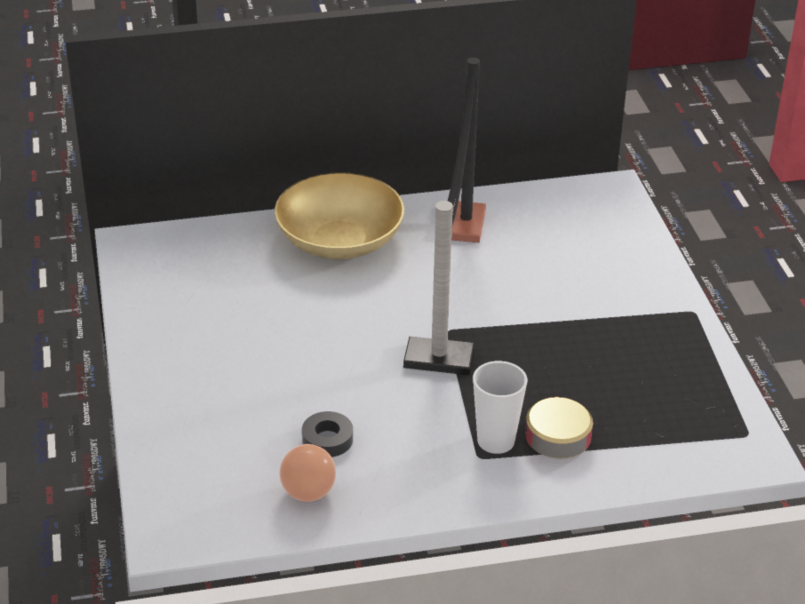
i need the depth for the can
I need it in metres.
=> 2.08
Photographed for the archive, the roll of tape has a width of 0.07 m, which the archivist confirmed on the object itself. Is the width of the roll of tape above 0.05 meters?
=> Yep
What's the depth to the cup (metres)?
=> 2.02
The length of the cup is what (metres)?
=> 0.12
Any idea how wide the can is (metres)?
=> 0.08
